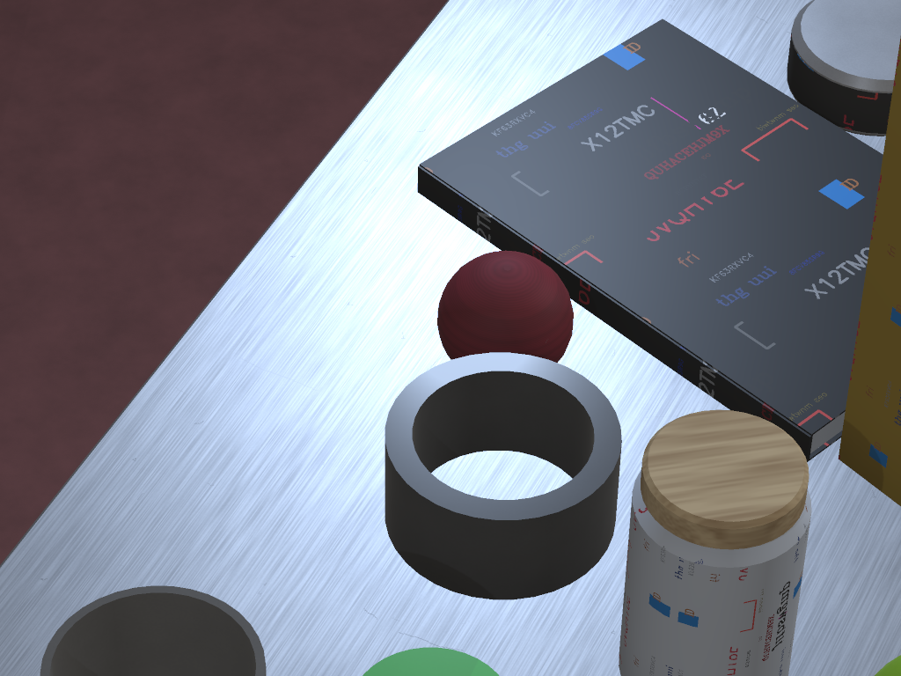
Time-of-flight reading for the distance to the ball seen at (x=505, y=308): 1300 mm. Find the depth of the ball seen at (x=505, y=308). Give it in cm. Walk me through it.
Depth ≈ 130.0 cm (your figure)
So the depth is 130.0 cm.
